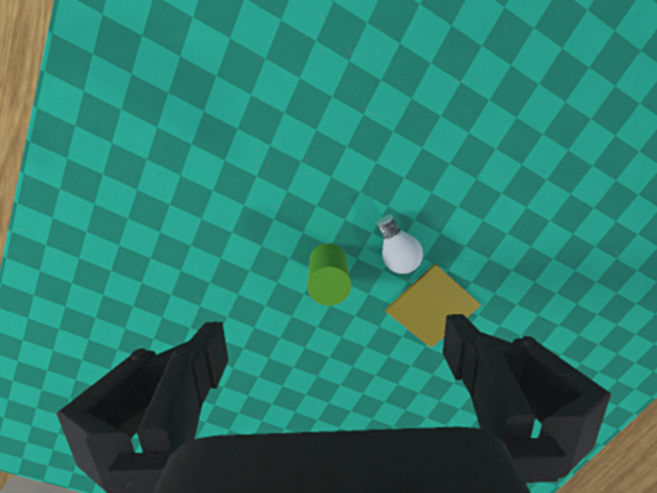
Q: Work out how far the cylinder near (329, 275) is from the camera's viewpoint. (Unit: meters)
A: 0.202 meters.
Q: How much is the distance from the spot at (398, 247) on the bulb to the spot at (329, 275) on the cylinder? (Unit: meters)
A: 0.049 meters.
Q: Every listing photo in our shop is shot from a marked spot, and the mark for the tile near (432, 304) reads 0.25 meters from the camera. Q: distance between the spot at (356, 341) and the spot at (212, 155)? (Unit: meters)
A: 0.17 meters.
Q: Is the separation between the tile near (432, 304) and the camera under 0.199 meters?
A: Nope.
